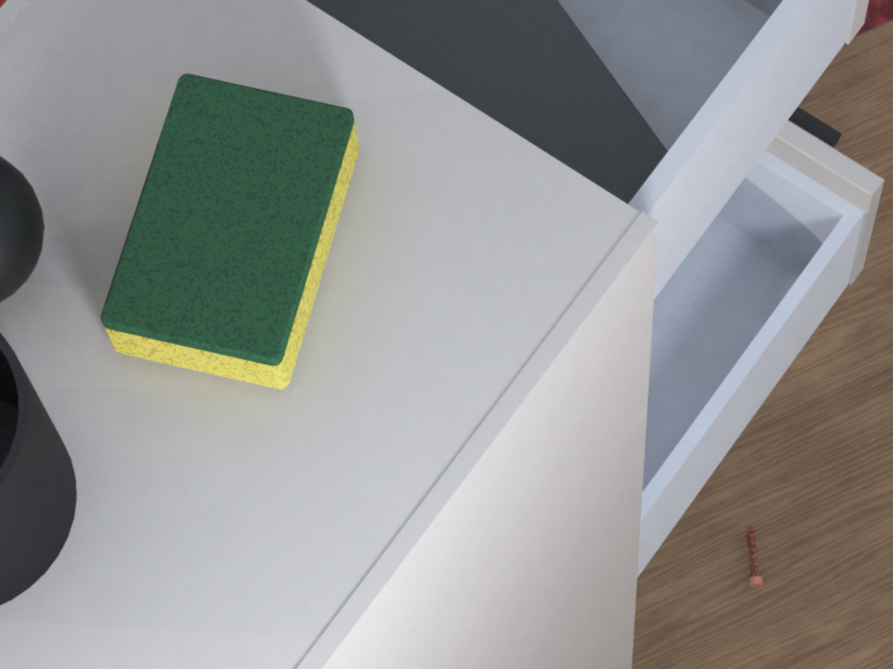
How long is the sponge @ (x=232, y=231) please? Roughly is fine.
approximately 10 cm
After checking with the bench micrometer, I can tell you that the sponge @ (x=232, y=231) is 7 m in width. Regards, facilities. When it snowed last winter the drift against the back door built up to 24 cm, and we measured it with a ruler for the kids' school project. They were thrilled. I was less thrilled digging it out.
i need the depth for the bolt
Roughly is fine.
approximately 158 cm
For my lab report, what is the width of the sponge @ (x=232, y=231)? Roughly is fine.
Roughly 7 cm. The 7 m figure must have the wrong number or unit.
